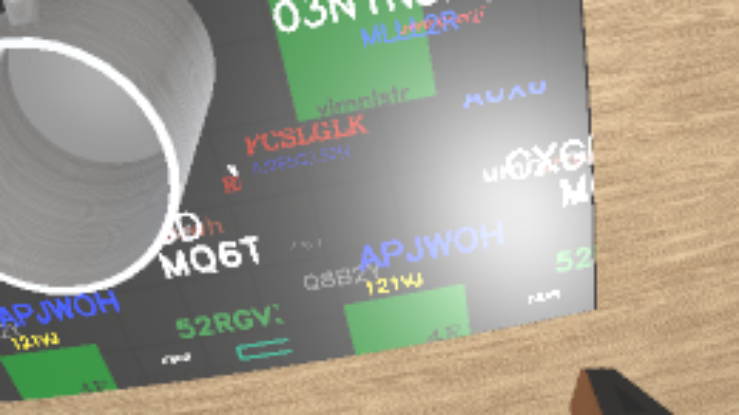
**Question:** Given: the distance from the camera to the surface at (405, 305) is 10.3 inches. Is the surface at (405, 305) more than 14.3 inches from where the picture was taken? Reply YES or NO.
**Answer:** NO

